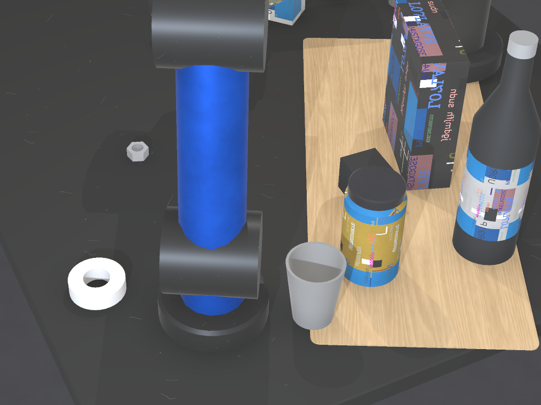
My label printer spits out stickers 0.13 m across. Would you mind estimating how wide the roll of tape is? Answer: Approx. 0.07 m
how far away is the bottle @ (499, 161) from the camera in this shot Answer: Approx. 1.24 m
